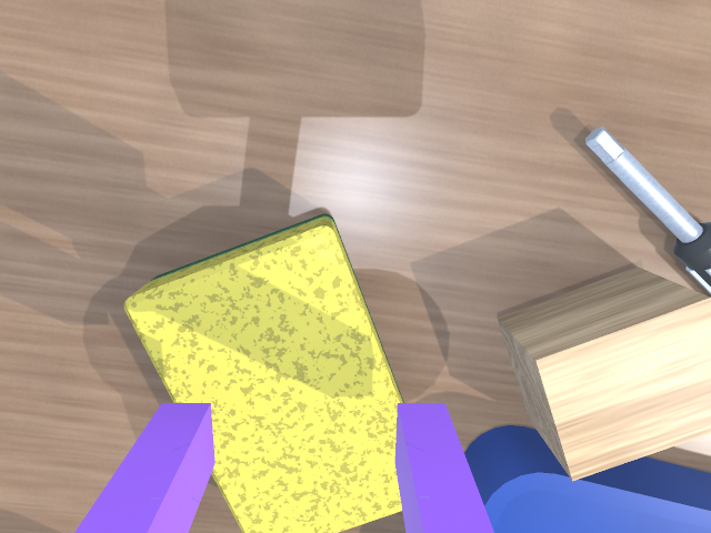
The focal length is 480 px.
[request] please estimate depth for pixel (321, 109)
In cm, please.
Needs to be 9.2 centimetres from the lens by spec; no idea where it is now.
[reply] 15.8 cm.
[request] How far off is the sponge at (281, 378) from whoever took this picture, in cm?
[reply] 15.3 cm.
